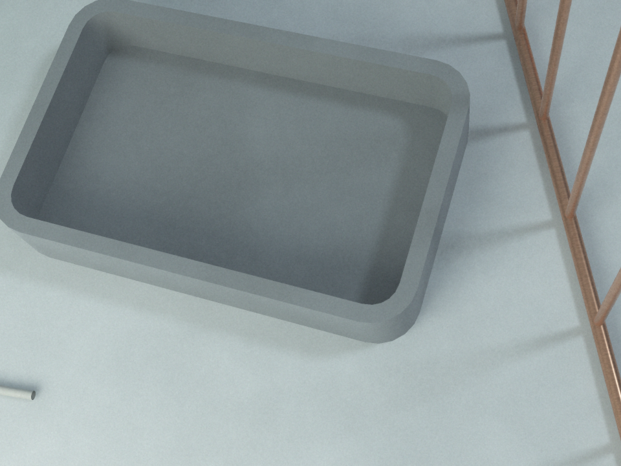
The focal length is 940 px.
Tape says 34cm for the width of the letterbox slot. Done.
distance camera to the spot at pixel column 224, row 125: 42cm.
